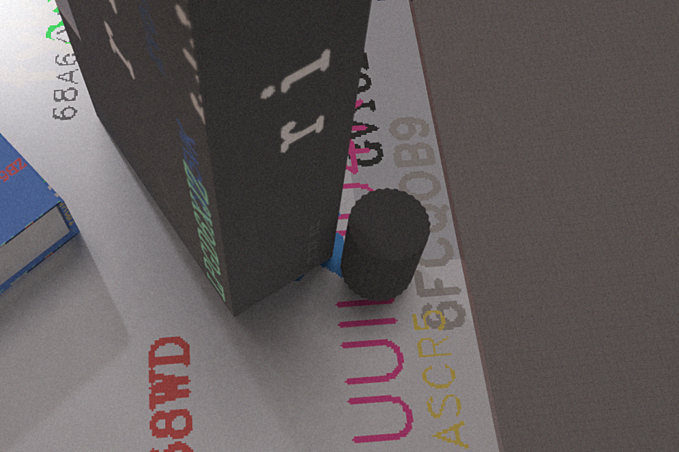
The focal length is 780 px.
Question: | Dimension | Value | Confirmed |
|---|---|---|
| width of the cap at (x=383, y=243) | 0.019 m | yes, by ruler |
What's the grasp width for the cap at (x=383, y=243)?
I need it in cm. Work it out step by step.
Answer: Real size = 1.9 cm (as stated)
So the width is 1.9 cm.
